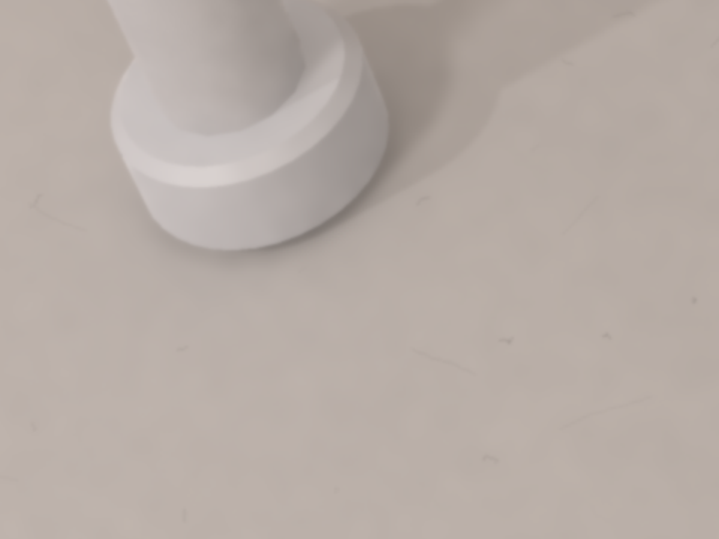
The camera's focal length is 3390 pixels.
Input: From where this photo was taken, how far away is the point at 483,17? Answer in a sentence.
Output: The distance between the lens and the point at 483,17 is 995 mm.
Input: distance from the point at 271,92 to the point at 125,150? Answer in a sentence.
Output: The segment joining the point at 271,92 and the point at 125,150 has a length of 47 mm.
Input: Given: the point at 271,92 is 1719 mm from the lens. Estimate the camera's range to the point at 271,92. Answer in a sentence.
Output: The scene depth at the point at 271,92 is 1719 mm.
